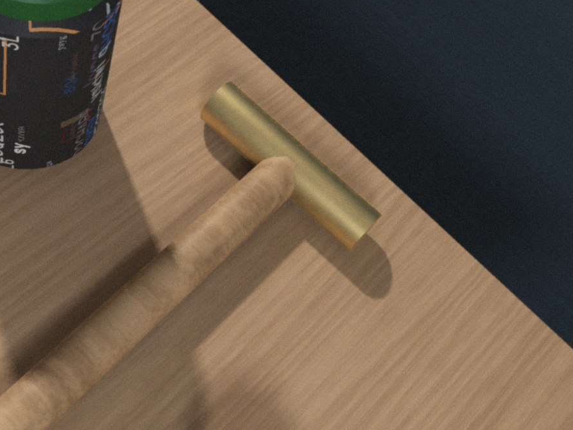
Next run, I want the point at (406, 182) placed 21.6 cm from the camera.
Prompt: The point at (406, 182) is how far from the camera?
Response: Approximately 95.6 cm.

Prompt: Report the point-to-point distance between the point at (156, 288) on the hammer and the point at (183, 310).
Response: About 3.1 cm, straight-line.

